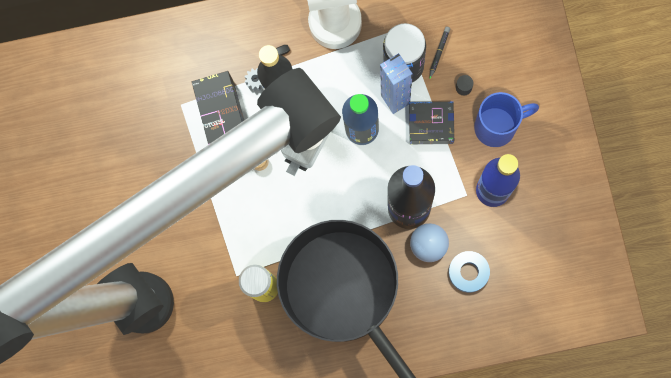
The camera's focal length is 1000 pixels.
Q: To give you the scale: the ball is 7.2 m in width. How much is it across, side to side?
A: 7.2 m can't be right. It looks like about 0.07 m.
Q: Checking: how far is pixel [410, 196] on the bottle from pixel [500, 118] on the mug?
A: 0.33 m
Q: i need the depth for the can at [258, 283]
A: 1.62 m
